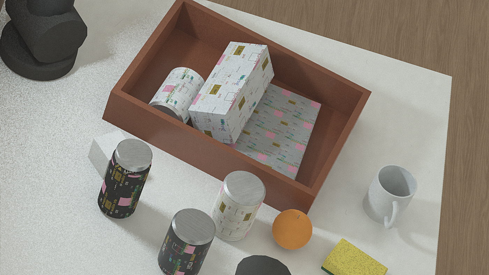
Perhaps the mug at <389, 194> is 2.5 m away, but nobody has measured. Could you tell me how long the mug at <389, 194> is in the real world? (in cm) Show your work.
Distance ≈ 292.9 cm
Edges: (374, 221), (404, 167)
Apparent size = √((404 − 374)² + (221 − 167)²) = 62 px
Focal length ≈ 1650 px
Real size = distance × apparent size ÷ focal length = 292.9 × 62 ÷ 1650 = 11.0 cm
